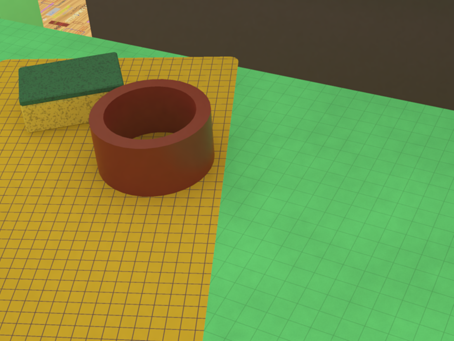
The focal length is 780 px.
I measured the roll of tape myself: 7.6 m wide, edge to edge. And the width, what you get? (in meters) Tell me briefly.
That 7.6 m doesn't fit this picture. I'd estimate 0.096 m.
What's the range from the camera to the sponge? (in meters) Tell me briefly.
0.688 m.
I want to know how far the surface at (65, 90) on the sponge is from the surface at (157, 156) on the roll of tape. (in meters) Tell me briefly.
Around 0.14 m, point to point.
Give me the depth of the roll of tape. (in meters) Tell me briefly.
Looks like 0.595 m.
